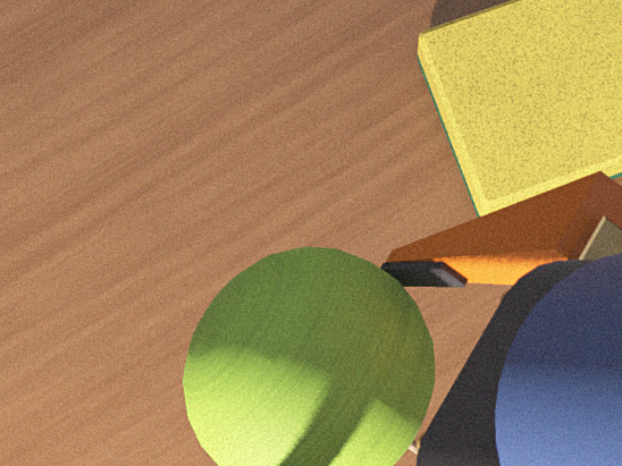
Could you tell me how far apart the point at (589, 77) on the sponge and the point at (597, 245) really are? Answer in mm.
434 mm
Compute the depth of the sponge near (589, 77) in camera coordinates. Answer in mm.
954 mm
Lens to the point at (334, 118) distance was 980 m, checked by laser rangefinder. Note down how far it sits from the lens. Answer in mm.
I think there's been a mix-up: it looks like 979 mm, not 980 m.
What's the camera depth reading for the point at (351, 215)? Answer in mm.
969 mm
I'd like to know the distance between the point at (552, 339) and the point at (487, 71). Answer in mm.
514 mm
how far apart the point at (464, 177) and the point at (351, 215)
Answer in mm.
45 mm
